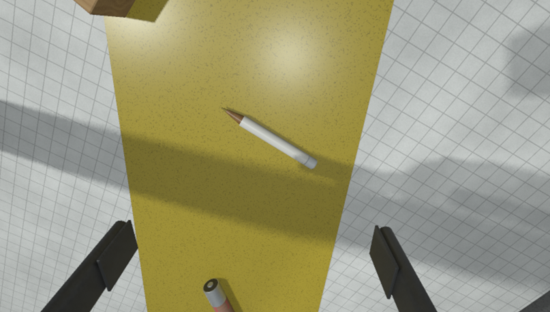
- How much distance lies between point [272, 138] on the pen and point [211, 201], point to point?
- approx 9.1 cm
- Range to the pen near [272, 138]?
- Roughly 21.6 cm from the viewpoint.
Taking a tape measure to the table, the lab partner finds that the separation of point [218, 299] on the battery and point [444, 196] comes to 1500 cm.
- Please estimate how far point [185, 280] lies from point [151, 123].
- Around 18.4 cm.
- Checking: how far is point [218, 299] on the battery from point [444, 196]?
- It looks closer to 24.4 cm, so I'd double-check that 1500 cm.
